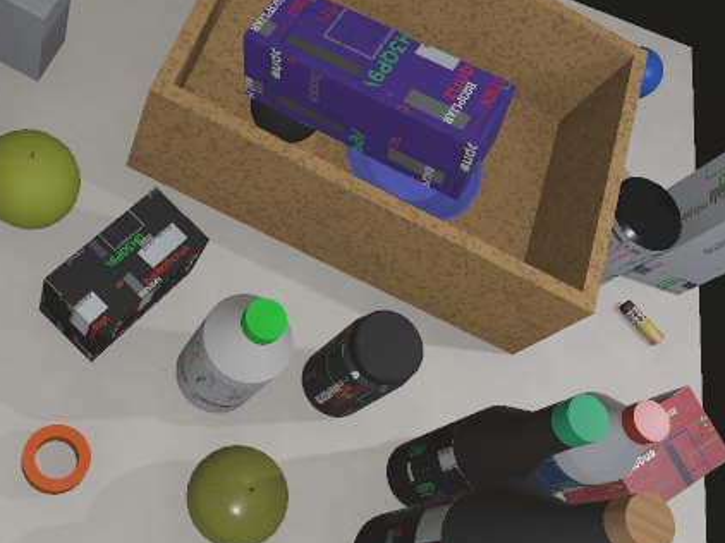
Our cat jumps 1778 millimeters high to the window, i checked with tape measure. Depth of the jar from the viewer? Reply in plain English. Roughly 622 millimeters from the viewpoint.
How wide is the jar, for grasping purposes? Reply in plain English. Close to 58 millimeters.
